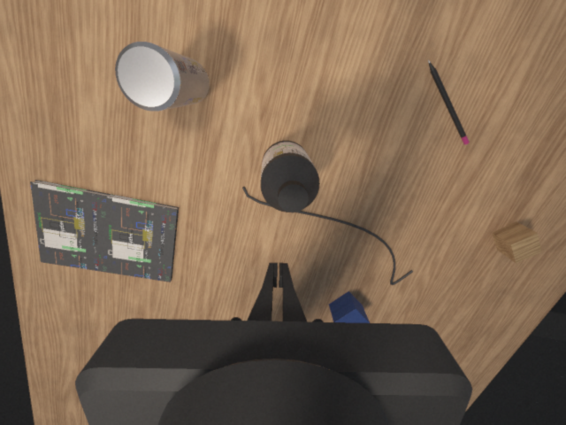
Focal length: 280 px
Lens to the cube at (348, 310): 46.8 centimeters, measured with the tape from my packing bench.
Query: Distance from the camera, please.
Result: 46.8 centimeters.
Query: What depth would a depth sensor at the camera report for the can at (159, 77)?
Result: Around 22.9 centimeters.
